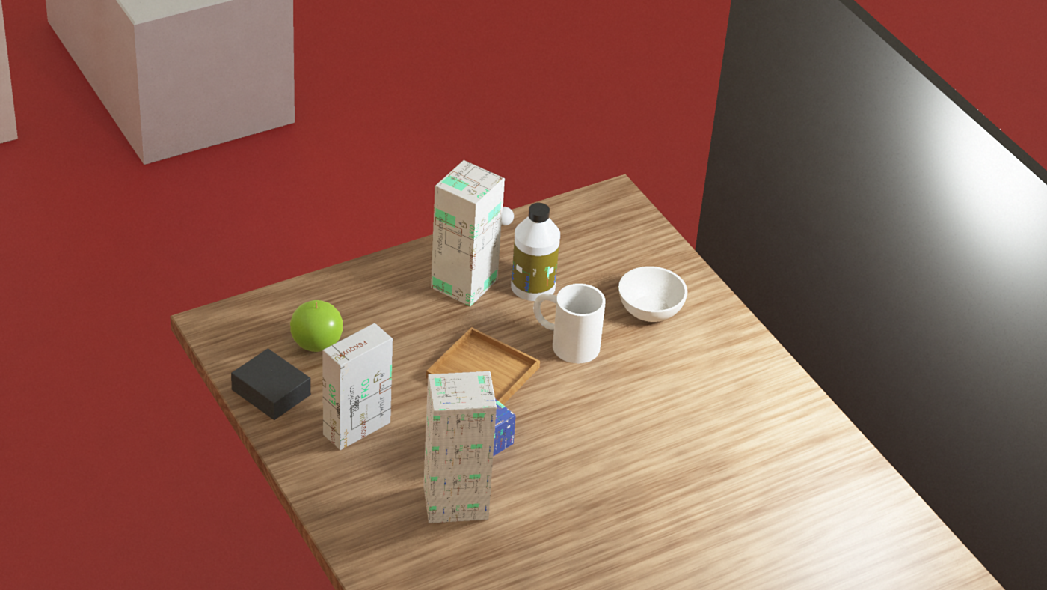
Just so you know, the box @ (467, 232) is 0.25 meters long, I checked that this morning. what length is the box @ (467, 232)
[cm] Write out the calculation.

True size: about 25.0 cm (from the question)
No estimate is needed, so the answer is 25.0 cm.
